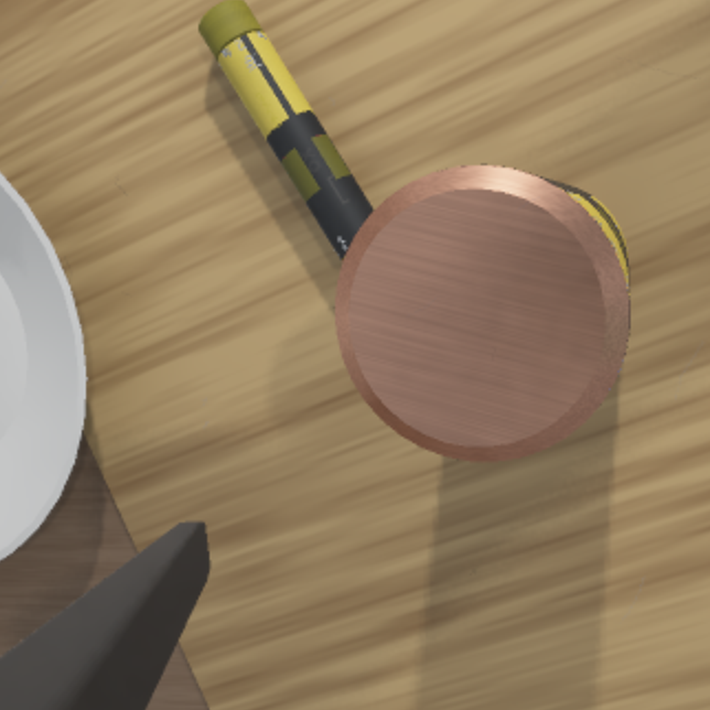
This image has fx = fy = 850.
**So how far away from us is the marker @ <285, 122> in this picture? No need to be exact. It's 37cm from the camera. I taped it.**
37cm

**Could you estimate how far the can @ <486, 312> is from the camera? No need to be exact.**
20cm

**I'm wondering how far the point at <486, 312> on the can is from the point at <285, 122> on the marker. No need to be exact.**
20cm

